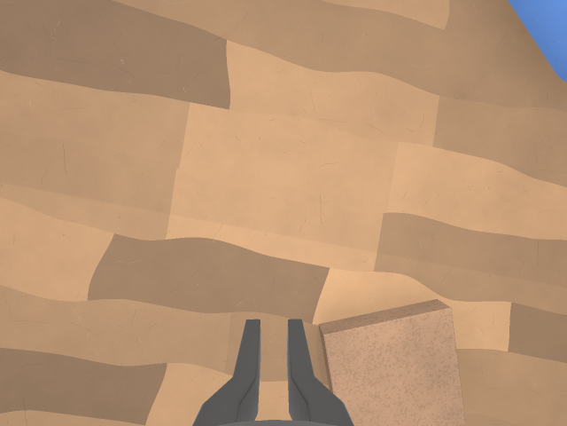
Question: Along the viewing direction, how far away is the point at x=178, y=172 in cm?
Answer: 23.7 centimetres.

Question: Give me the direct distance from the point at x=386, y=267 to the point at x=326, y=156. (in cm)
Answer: 10.6 centimetres.

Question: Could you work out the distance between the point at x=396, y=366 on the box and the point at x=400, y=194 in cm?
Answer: 13.7 centimetres.

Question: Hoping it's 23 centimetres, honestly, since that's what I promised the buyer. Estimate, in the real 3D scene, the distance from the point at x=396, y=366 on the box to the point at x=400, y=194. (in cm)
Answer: 13.7 centimetres.

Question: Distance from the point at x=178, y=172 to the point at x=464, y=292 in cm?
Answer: 26.1 centimetres.

